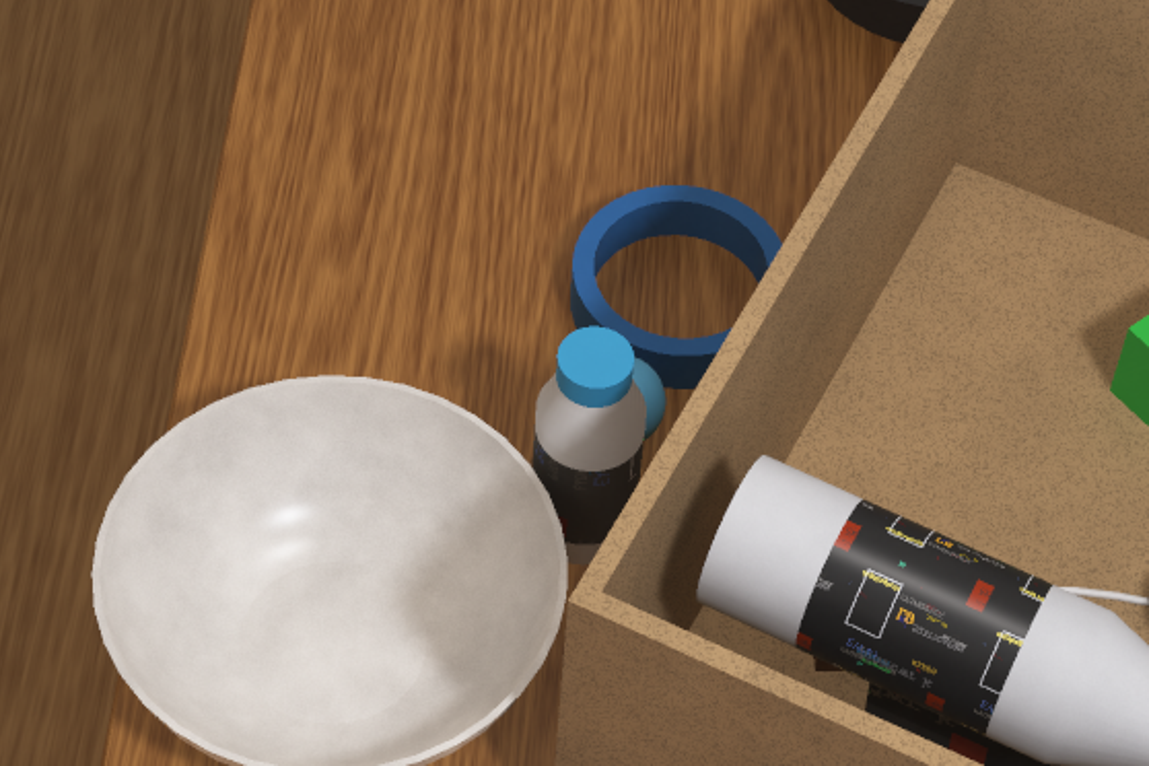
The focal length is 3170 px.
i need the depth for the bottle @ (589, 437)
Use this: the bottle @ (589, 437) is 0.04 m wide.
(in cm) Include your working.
True span ≈ 4.0 cm (from the question)
Opposite edges: (533, 441), (640, 449)
Apparent span = √((640 − 533)² + (449 − 441)²) = 107 px
Distance = focal length × true span / apparent span = 3170 × 4.0 / 107 = 118.5 cm
